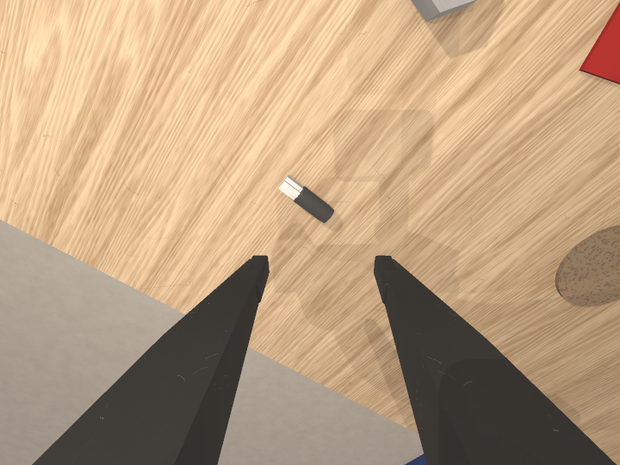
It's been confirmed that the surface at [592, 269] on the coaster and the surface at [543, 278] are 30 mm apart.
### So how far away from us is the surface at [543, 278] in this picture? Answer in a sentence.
The distance from the camera to the surface at [543, 278] is 199 mm.

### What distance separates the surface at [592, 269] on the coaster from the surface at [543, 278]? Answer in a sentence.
In the real scene, the surface at [592, 269] on the coaster and the surface at [543, 278] are separated by 30 mm, point to point.

